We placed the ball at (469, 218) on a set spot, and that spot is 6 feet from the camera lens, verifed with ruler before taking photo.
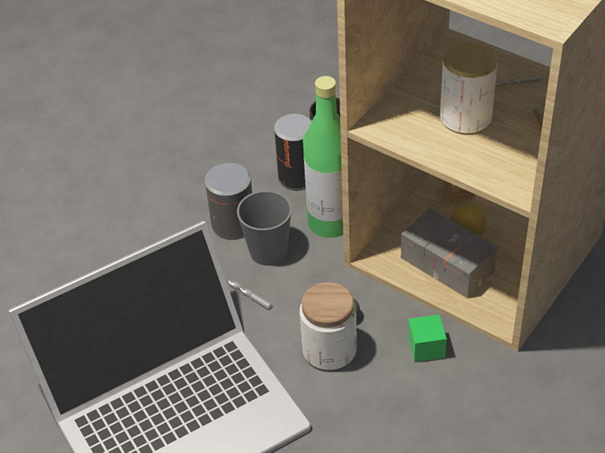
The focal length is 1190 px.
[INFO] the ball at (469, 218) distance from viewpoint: 6 feet.
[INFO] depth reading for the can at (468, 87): 5 feet.
